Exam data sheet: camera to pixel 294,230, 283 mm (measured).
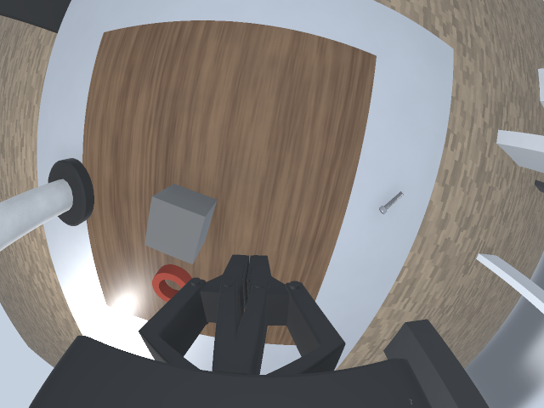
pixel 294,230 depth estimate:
283 mm
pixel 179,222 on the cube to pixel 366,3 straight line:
382 mm
